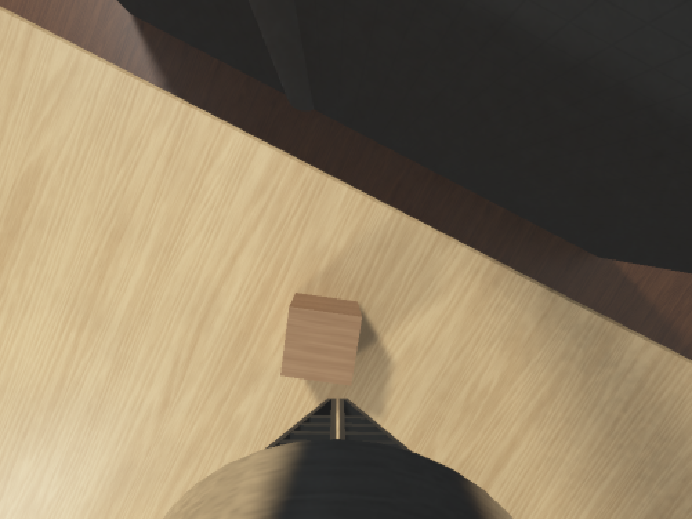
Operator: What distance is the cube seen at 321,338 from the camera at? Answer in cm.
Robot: 22 cm.
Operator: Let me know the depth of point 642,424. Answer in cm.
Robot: 27 cm.
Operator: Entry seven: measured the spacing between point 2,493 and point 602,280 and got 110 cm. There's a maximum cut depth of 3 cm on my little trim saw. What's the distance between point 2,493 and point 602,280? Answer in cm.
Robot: 110 cm.
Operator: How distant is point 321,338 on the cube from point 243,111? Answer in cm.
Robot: 83 cm.
